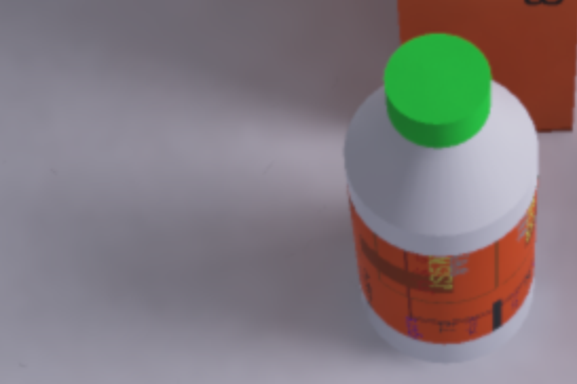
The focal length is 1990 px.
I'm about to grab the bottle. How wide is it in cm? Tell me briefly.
I'd say 5.5 cm.

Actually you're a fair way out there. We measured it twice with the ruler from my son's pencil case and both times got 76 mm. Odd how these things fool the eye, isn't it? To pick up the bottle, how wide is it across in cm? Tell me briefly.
From what you told me, 7.6 cm.

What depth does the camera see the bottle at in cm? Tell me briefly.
79 cm from the camera.

